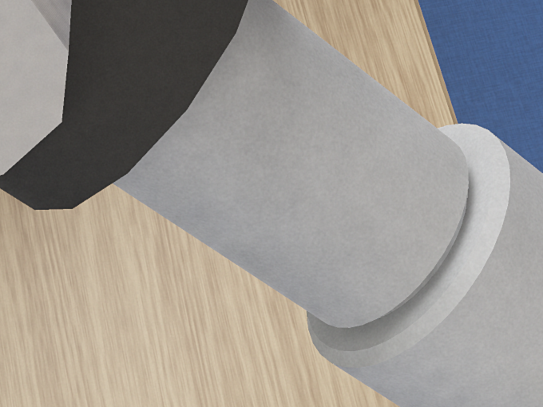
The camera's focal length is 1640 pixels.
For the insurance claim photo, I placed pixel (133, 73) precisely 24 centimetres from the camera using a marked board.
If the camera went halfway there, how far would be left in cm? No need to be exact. 12
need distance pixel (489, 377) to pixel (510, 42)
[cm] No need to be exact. 103
